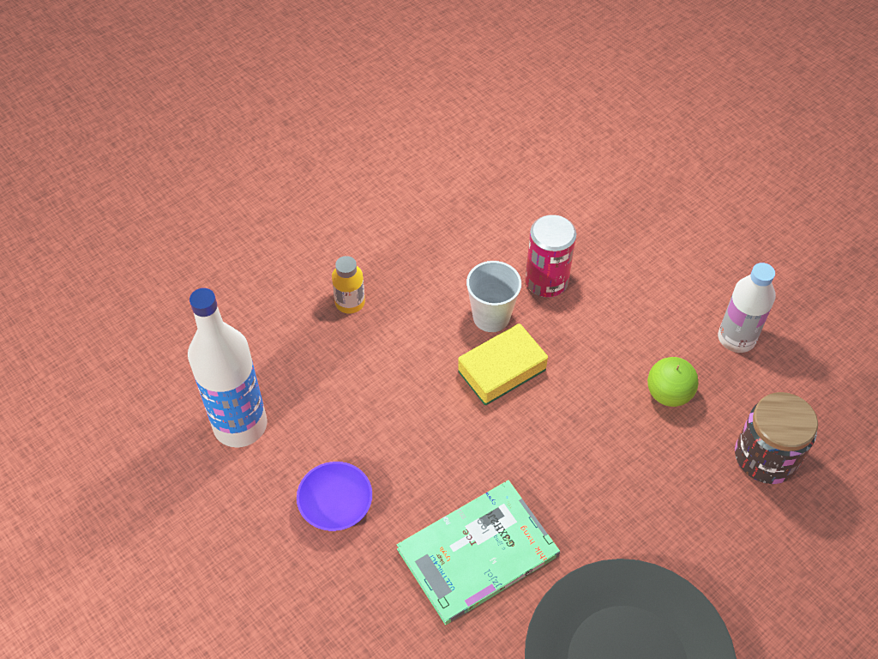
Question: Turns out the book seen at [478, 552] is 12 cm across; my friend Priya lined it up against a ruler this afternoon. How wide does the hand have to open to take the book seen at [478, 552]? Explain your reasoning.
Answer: Actual size = 12.0 cm (your figure)
So the width is 12.0 cm.
